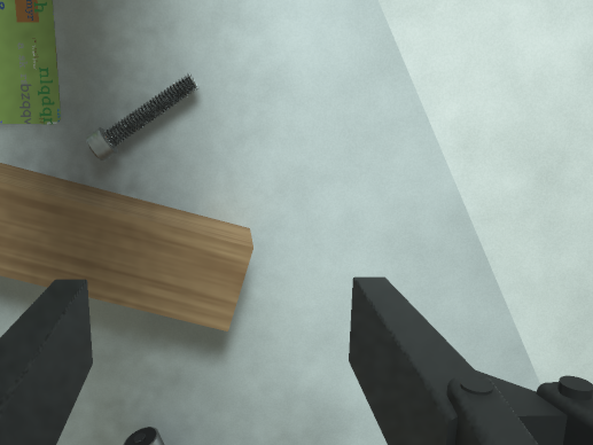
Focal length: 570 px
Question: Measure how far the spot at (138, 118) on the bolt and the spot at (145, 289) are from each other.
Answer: around 6.9 cm

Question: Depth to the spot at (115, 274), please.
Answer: around 22.4 cm

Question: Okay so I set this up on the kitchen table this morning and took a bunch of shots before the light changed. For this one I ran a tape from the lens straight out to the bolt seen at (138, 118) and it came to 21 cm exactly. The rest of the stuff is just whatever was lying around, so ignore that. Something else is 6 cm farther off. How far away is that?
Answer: 27 cm

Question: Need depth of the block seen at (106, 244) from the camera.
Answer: around 20.5 cm

